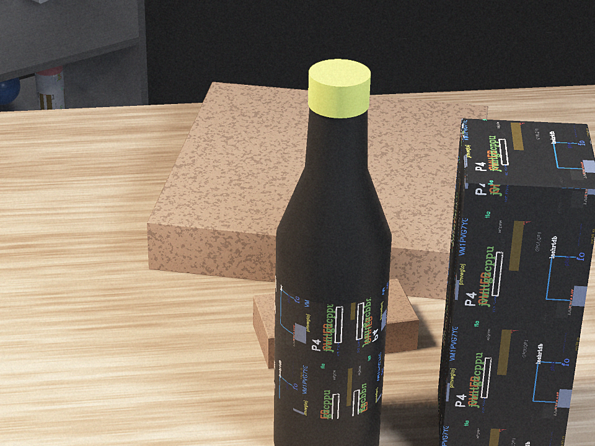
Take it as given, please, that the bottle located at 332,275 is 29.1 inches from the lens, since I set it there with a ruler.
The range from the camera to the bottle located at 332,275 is 29.1 inches.
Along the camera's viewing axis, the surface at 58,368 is 34.9 inches out.
